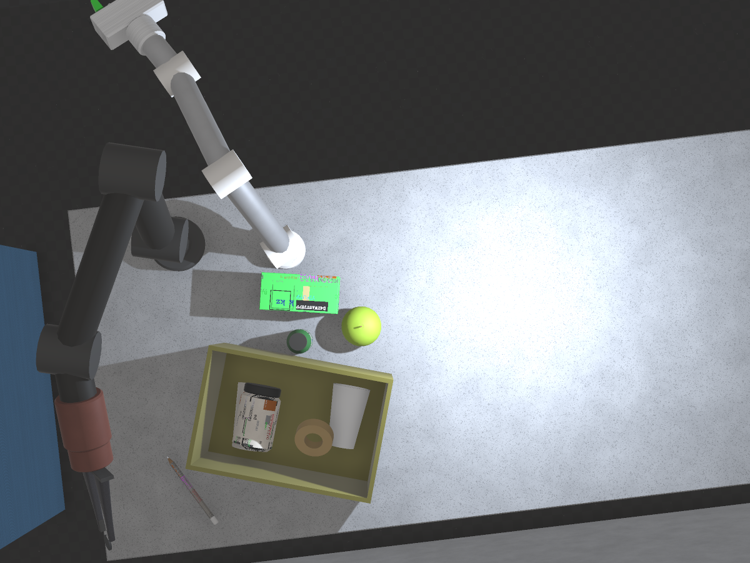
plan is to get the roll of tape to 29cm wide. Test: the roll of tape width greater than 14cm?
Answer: Nope.
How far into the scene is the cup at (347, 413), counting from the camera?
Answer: Maybe 221cm.
